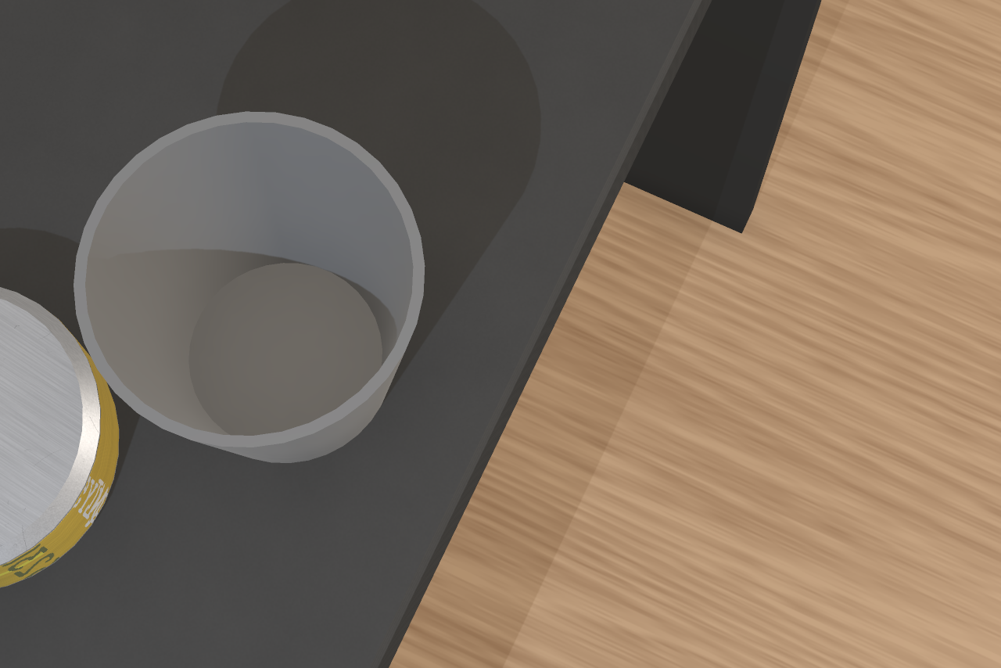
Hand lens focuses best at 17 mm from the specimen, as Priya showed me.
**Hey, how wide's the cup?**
90 mm.

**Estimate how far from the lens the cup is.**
596 mm.

